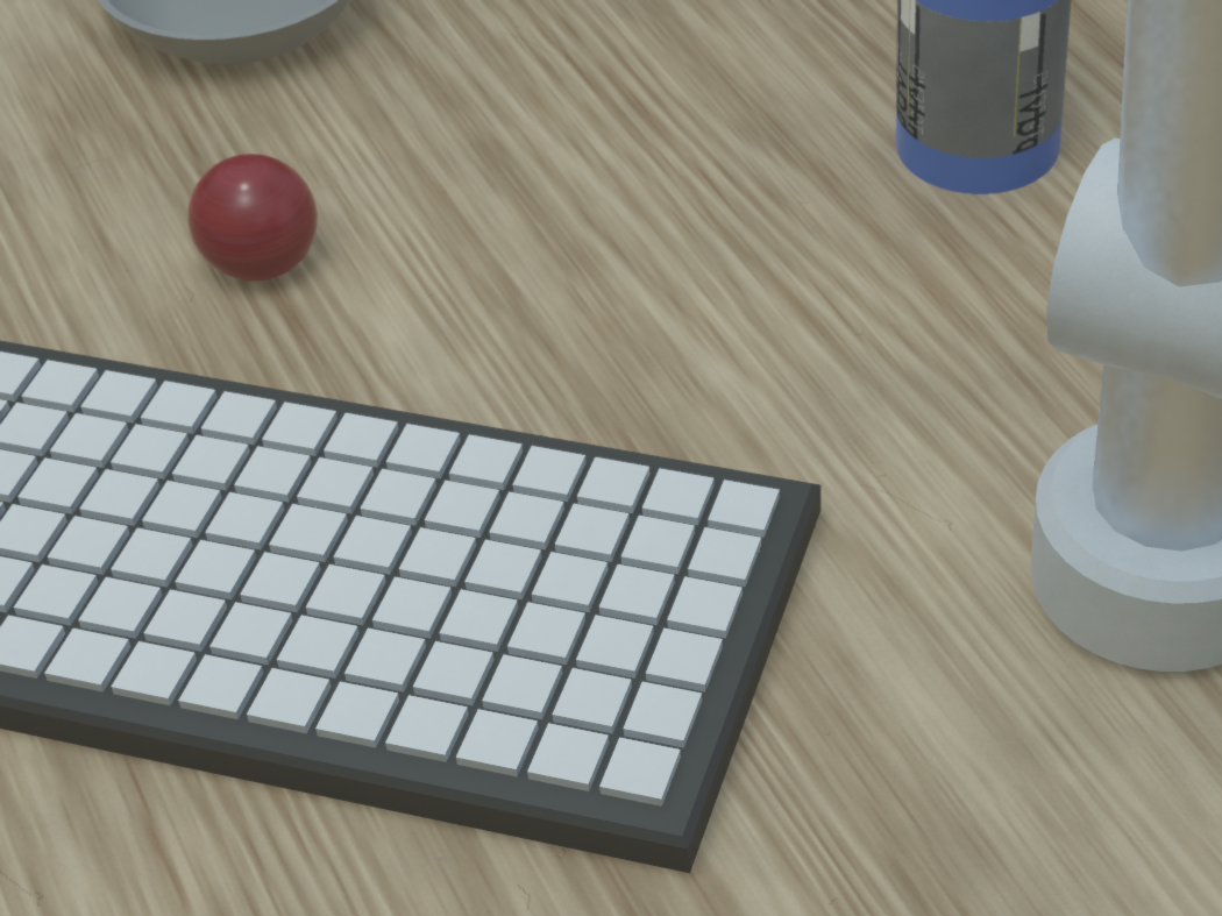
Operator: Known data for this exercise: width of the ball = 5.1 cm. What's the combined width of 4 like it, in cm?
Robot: Going by the figure you gave, it's 20.4 cm.
